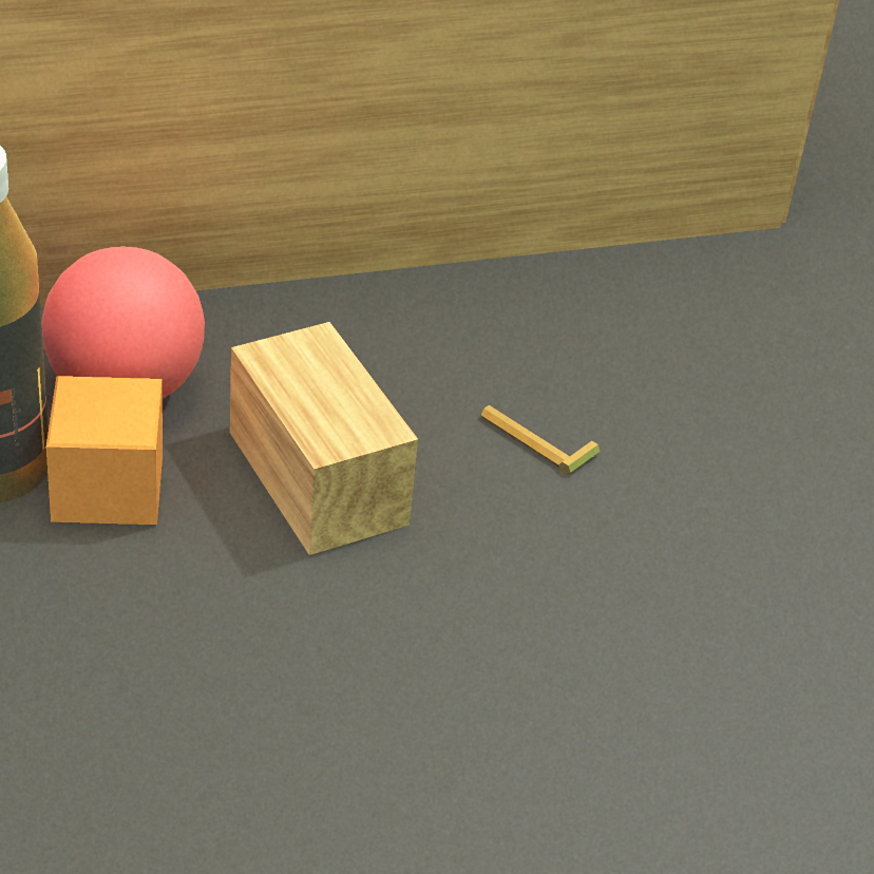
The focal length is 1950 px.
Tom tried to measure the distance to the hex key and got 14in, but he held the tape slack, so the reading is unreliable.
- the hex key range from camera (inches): 31
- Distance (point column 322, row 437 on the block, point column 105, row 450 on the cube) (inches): 3
